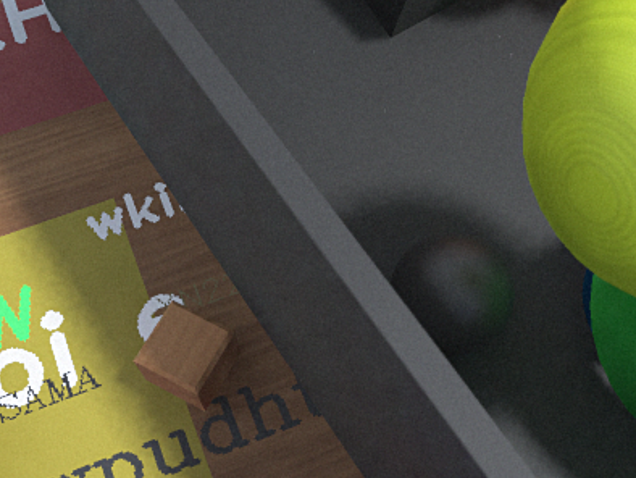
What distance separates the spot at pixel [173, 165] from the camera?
approx. 26.6 cm
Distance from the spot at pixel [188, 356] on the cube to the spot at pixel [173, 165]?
approx. 6.3 cm
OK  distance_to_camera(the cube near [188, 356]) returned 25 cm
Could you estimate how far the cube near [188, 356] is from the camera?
25 cm
